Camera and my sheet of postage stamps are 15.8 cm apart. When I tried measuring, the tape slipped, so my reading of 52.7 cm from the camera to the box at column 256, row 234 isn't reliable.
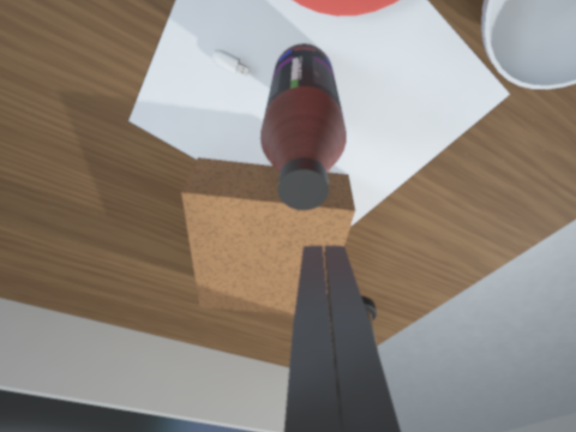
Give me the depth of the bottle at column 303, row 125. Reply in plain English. Depth: 19.8 cm.
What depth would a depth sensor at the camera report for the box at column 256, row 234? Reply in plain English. It's 38.7 cm away.
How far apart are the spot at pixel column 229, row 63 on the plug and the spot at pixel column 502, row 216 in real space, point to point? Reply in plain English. Straight line: 42.7 cm.
